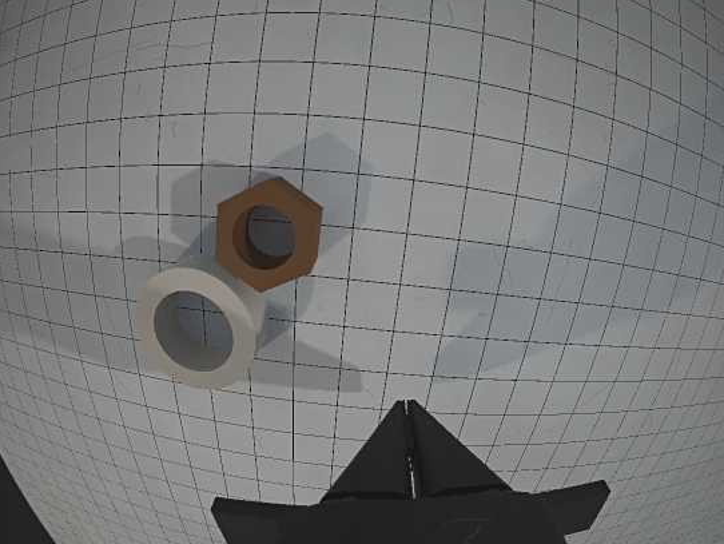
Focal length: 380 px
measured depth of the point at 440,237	5.2 inches.
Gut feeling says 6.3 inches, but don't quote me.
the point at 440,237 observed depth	5.2 inches.
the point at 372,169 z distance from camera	4.9 inches.
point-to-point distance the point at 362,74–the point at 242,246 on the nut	2.8 inches.
